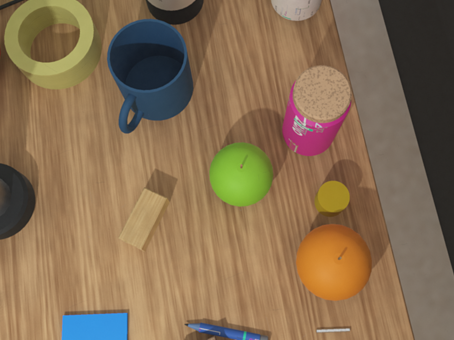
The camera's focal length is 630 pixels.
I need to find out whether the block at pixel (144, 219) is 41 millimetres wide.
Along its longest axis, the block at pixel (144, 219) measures 64 millimetres.
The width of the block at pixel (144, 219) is 33 millimetres.
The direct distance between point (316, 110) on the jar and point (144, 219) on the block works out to 236 millimetres.
